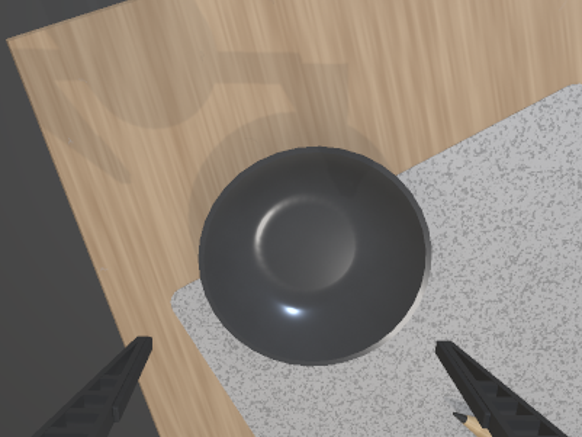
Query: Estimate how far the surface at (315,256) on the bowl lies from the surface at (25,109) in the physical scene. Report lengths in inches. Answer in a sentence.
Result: The surface at (315,256) on the bowl and the surface at (25,109) are 43.9 inches apart.
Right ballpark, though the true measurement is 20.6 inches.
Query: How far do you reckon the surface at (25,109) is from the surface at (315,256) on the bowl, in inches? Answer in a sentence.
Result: The straight-line distance between the surface at (315,256) on the bowl and the surface at (25,109) is 20.6 inches.
